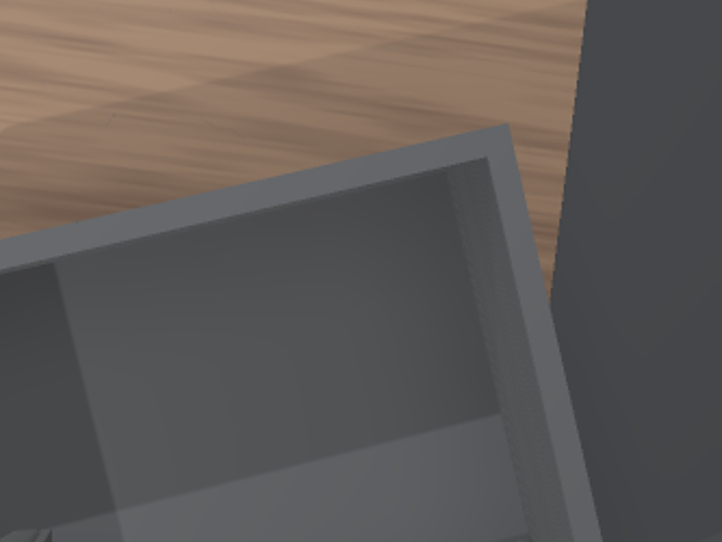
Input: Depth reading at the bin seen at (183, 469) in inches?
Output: Its depth is about 12.6 inches.
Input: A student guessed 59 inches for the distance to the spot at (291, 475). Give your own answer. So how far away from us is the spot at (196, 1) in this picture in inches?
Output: Around 12.5 inches.
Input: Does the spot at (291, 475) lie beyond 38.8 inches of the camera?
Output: no
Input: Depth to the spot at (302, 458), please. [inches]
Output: About 12.7 inches from the camera.
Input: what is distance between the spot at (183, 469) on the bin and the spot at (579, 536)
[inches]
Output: My estimate is 4.8 inches.
